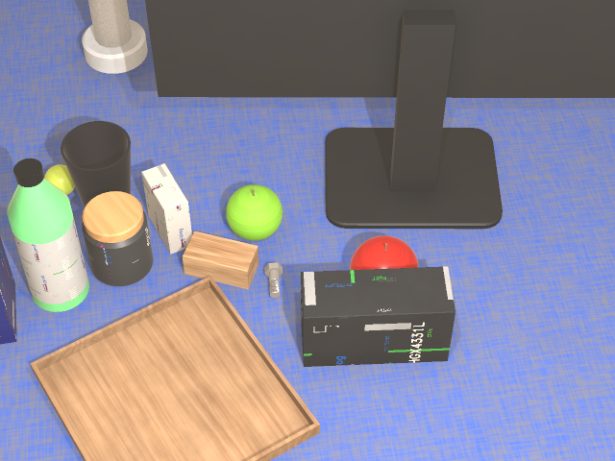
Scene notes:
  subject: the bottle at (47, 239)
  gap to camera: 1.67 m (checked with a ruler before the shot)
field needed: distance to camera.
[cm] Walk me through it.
Distance from the camera ≈ 167.0 cm, as given
Answer: 167.0 cm
